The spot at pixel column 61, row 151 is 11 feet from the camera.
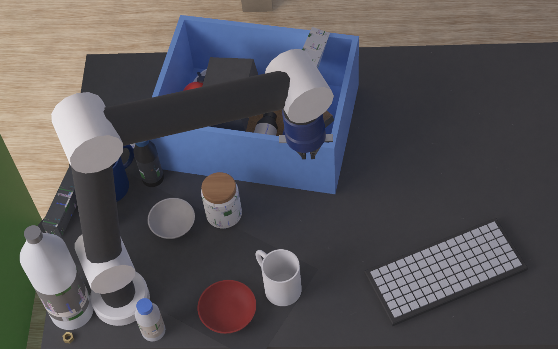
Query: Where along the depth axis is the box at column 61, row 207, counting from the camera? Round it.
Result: approximately 7 feet
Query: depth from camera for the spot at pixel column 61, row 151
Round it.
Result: 11 feet
